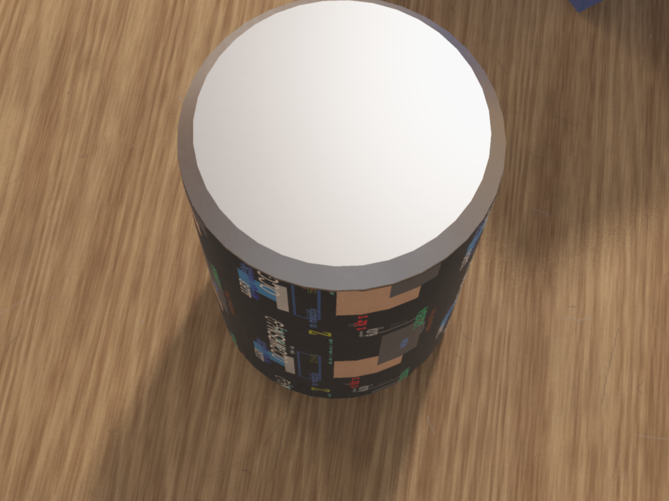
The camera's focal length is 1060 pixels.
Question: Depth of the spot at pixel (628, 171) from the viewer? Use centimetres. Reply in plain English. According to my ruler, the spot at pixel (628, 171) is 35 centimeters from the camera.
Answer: Based on your figure, 35 centimeters.

